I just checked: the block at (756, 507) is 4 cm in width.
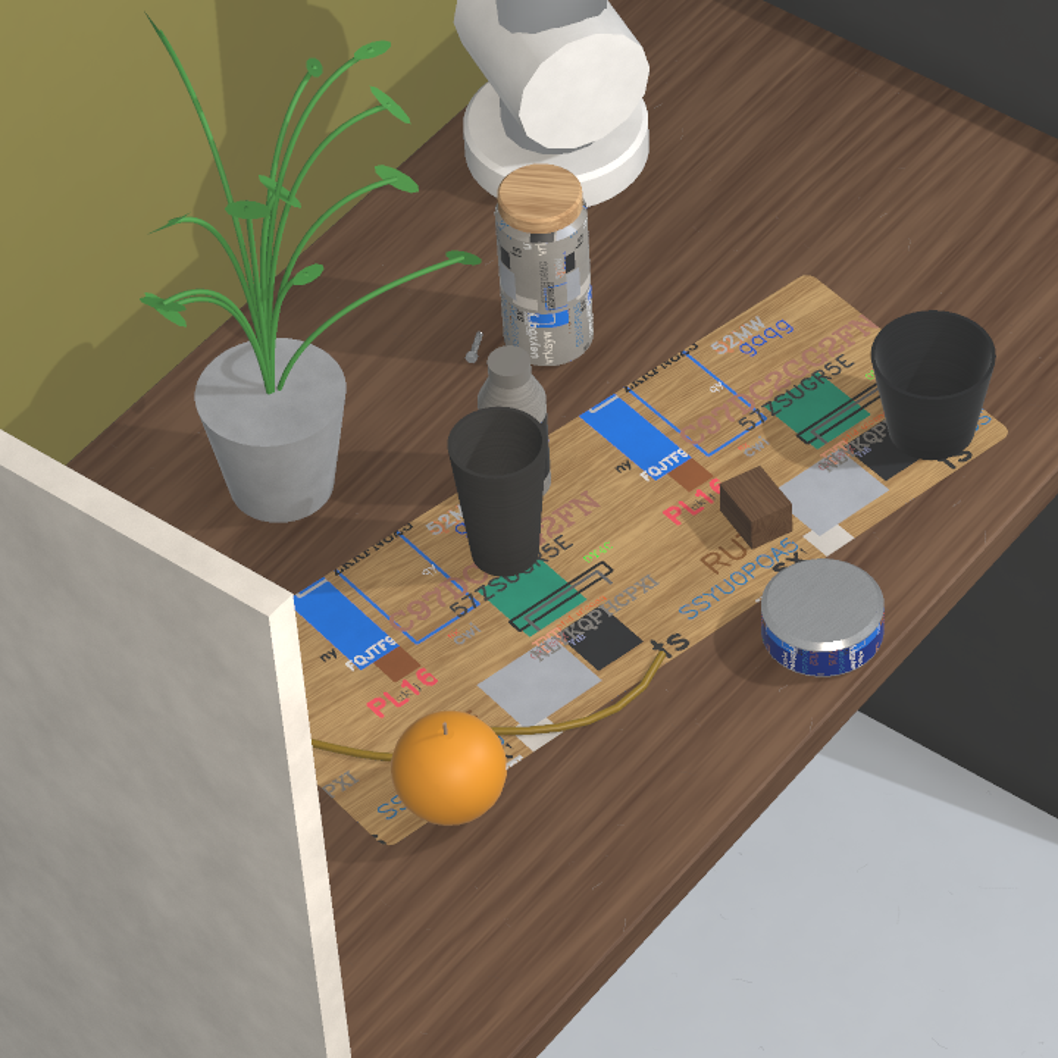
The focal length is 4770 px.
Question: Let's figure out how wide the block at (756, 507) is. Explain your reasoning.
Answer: Real size ≈ 4.0 cm (given)
So the width is 4.0 cm.
